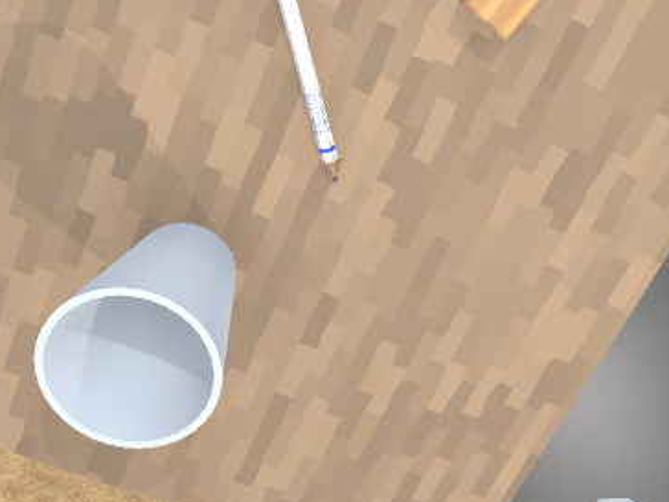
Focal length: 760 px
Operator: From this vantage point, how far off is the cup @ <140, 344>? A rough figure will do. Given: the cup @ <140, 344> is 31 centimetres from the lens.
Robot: 31 centimetres, as you mentioned.
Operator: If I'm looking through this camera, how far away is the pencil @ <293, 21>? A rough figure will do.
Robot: The depth is 28 centimetres.
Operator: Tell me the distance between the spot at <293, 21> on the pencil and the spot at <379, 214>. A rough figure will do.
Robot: 9 centimetres
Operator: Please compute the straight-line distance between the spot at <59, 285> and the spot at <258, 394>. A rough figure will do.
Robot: Straight line: 10 centimetres.
